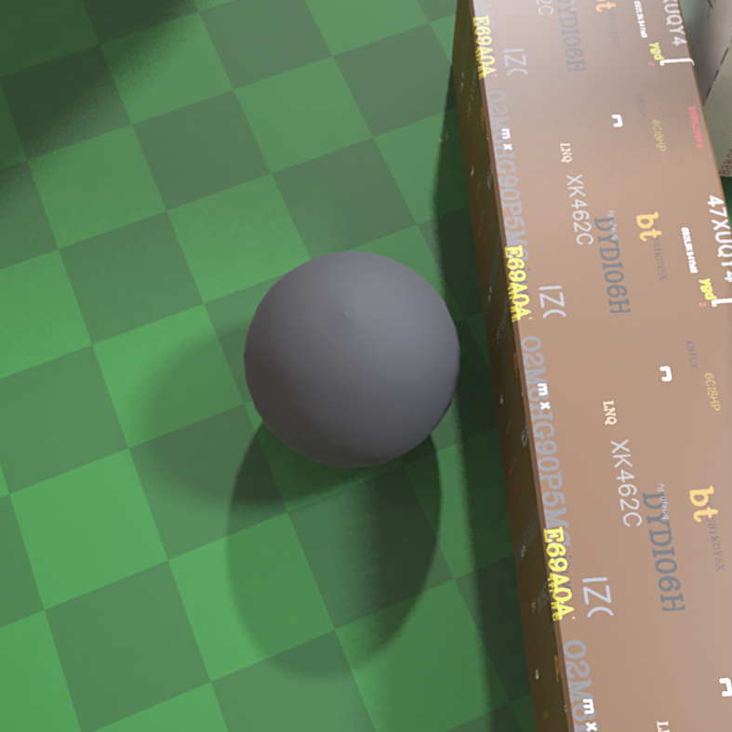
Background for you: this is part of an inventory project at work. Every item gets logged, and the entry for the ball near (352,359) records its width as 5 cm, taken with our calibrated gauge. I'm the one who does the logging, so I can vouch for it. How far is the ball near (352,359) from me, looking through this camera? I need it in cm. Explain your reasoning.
Physical span ≈ 5.0 cm (as stated)
Edges: (250, 393), (454, 325)
Apparent span = √((454 − 250)² + (393 − 325)²) = 215 px
Focal length ≈ 1120 px
Distance from the camera = focal length × physical span / apparent span = 1120 × 5.0 / 215 = 26.0 cm
